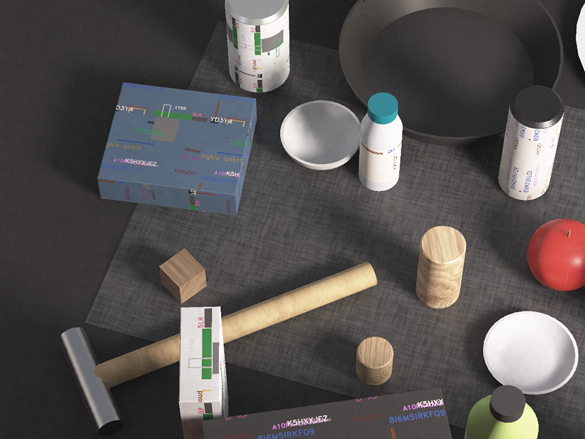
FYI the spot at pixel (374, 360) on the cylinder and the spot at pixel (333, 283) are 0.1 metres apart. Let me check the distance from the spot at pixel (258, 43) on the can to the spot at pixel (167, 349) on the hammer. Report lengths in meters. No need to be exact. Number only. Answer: 0.3
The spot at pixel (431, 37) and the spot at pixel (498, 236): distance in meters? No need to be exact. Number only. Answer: 0.3
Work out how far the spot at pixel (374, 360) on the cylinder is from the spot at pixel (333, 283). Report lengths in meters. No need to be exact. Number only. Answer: 0.1
